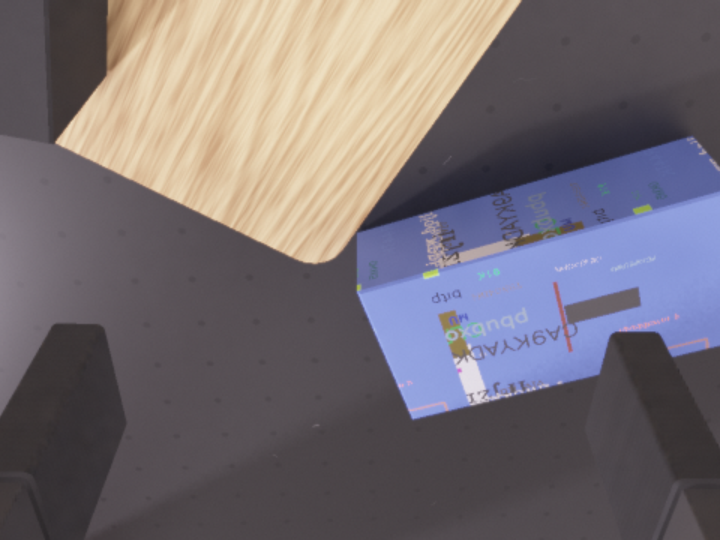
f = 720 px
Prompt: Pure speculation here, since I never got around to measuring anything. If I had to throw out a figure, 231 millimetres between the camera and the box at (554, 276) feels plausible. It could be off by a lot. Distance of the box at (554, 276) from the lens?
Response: Around 214 millimetres

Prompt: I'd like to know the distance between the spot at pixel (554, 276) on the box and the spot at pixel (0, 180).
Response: Around 176 millimetres

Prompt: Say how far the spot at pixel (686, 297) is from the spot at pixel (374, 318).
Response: Around 95 millimetres

